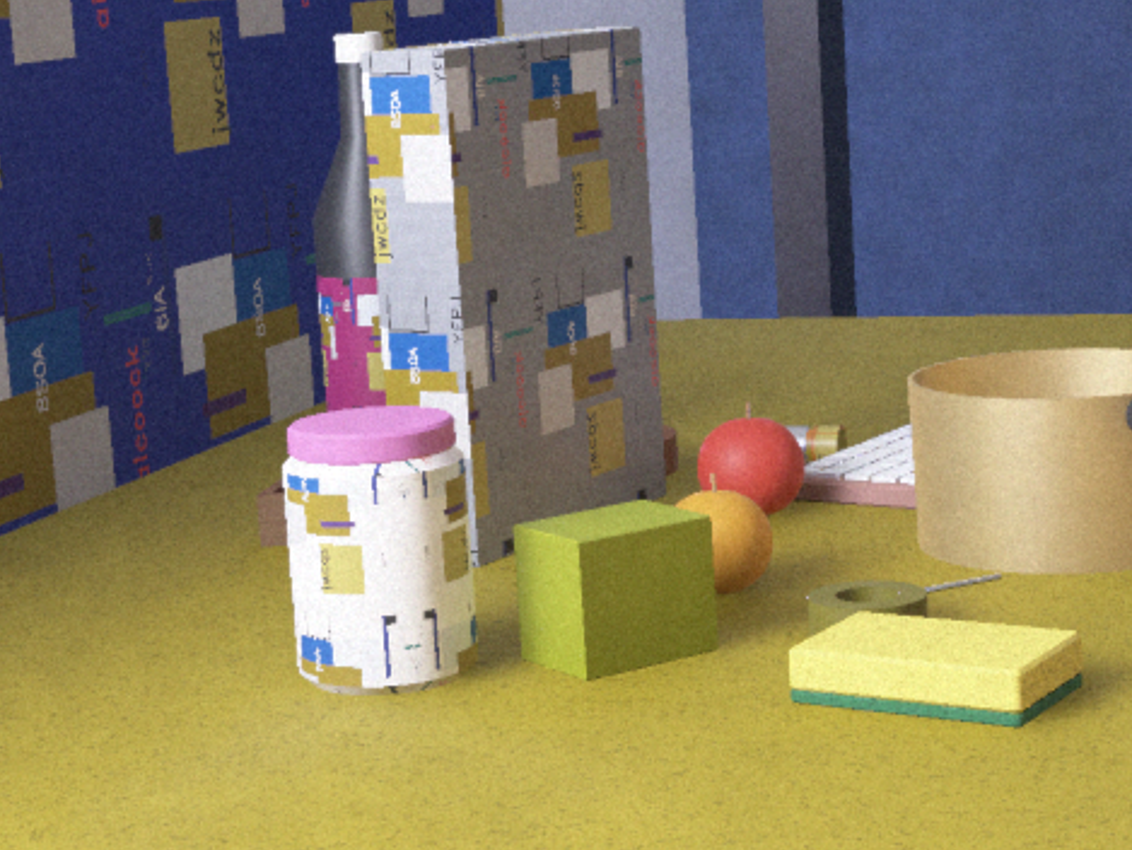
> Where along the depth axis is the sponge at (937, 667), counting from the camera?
Roughly 1184 mm
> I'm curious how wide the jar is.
Roughly 86 mm
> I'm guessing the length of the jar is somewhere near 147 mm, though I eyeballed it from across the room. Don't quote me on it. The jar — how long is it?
Roughly 138 mm
